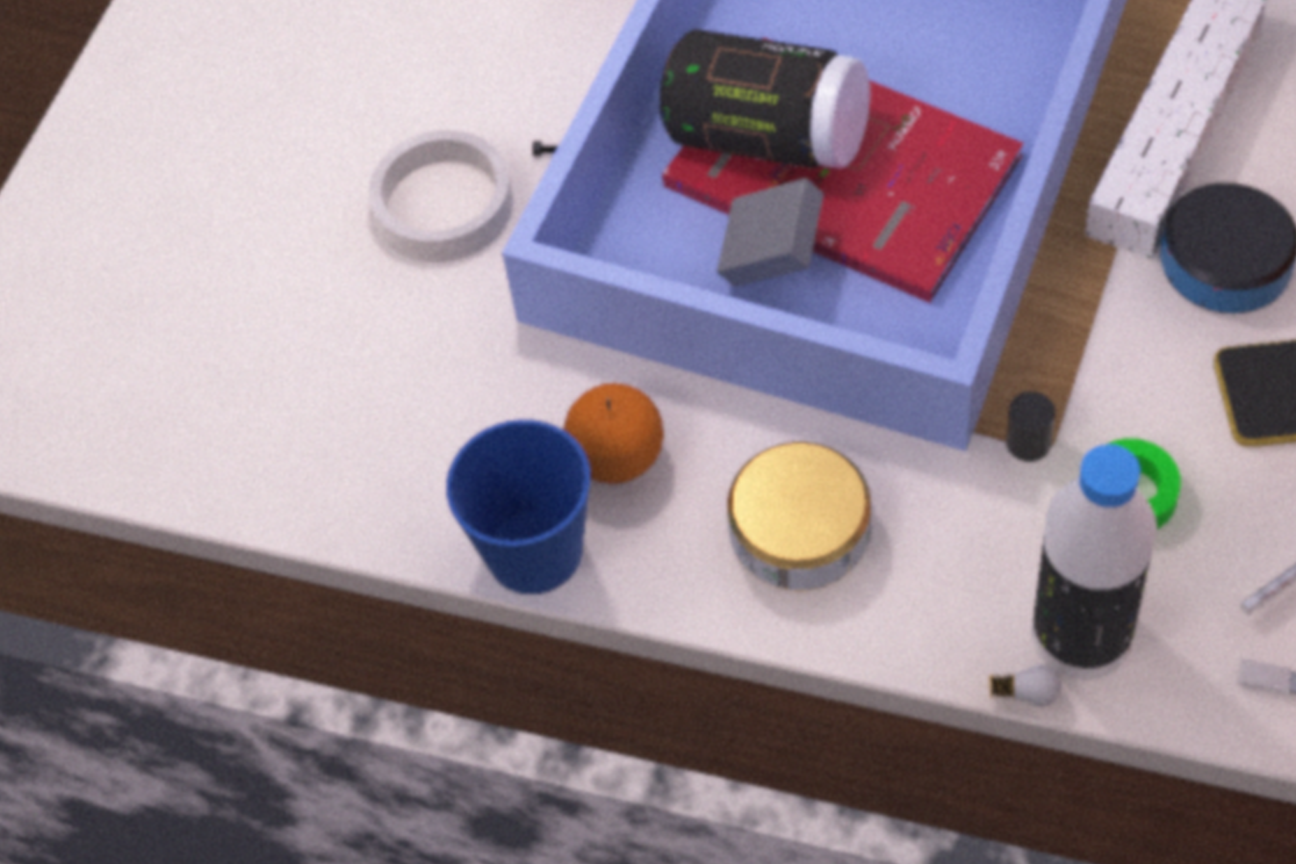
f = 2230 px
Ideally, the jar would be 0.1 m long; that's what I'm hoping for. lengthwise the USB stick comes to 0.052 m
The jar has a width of 0.07 m.
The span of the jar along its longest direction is 0.13 m.
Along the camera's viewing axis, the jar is 1.43 m out.
